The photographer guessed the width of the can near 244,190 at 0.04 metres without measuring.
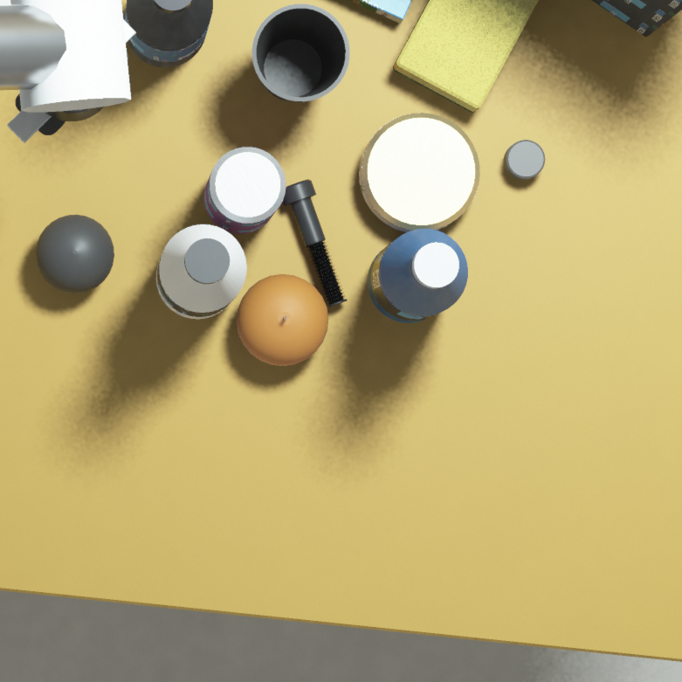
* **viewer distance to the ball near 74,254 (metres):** 2.88
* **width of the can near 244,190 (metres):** 0.05
